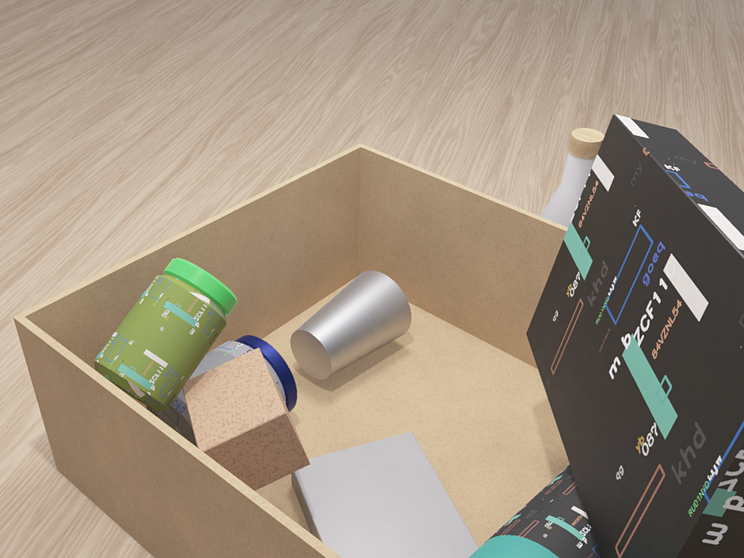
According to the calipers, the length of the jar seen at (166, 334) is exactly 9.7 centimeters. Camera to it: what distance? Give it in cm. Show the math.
Actual span = 9.7 cm (given)
Opposite edges: (125, 392), (208, 273)
Apparent span = √((208 − 125)² + (392 − 273)²) = 145 px
Focal length ≈ 820 px
Distance from the camera = focal length × actual span ÷ apparent span = 820 × 9.7 ÷ 145 = 54.9 cm
